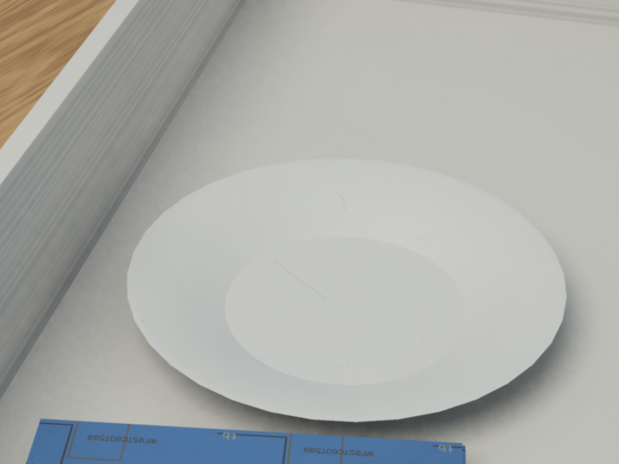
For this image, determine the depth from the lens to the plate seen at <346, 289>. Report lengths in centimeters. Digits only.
53.6
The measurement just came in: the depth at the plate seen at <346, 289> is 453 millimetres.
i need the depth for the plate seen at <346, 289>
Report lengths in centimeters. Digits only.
45.3
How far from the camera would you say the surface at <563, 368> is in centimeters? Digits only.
42.9
